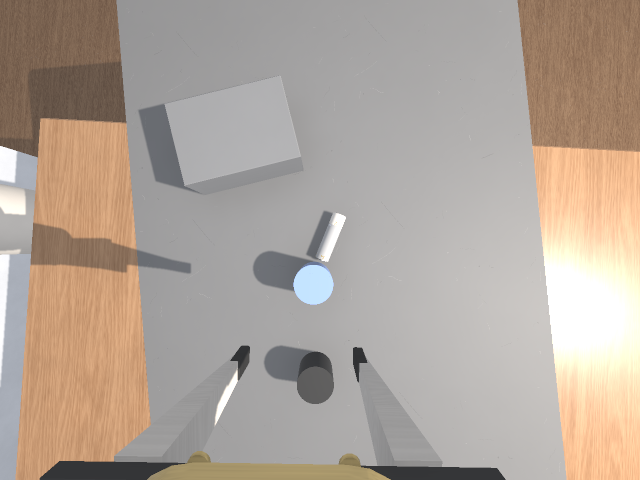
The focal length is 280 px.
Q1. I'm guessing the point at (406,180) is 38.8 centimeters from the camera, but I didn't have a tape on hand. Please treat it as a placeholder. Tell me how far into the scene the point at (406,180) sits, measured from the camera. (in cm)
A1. 30.3 centimeters

